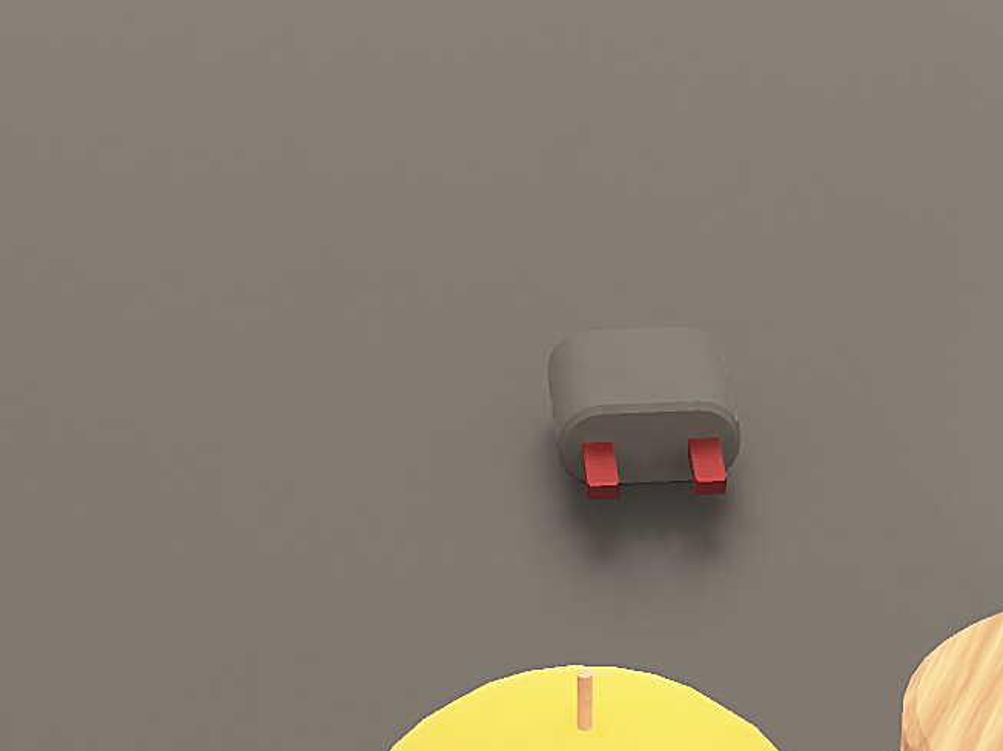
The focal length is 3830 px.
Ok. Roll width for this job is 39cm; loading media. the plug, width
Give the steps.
Distance from the camera ≈ 79.2 cm
Endpoints: (553, 416), (734, 408)
Size in the image = sqrt((734 - 553)^2 + (416 - 408)^2) = 181 px
Real size = distance from the camera * size in the image / focal length = 79.2 * 181 / 3830 = 3.7 cm
